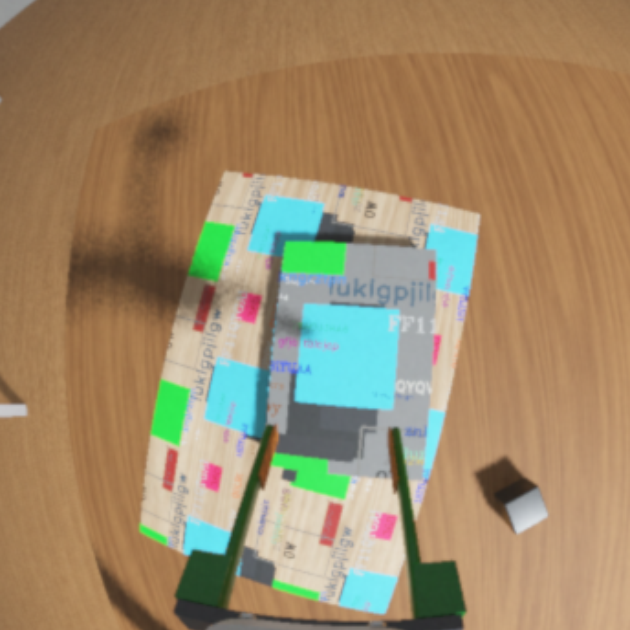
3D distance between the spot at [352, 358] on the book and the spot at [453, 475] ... 13 centimeters.
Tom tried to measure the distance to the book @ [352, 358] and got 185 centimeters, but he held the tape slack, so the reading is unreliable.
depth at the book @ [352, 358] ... 26 centimeters.
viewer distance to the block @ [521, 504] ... 22 centimeters.
